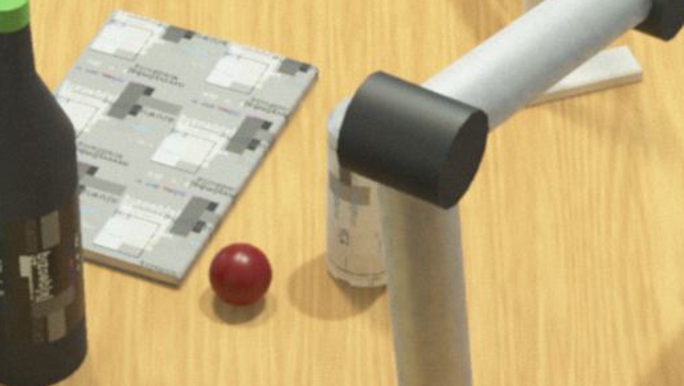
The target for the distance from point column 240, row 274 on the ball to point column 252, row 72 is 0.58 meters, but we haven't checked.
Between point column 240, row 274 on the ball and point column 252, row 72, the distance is 0.24 meters.
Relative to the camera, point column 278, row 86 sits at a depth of 2.41 meters.
